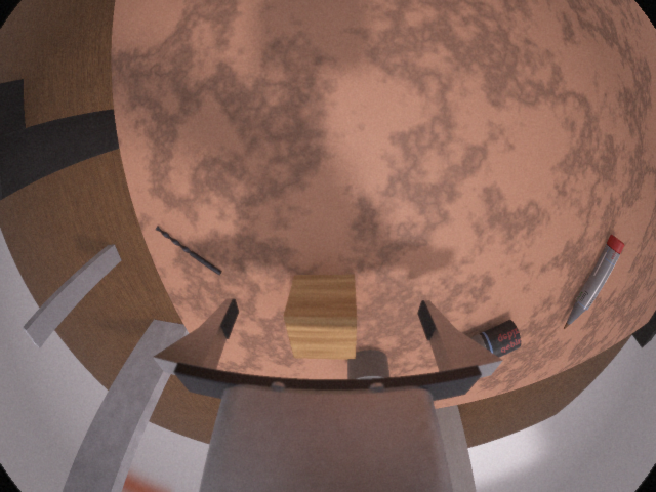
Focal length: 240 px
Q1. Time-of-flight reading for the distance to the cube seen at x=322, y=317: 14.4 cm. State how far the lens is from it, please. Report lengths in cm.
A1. 14.4 cm

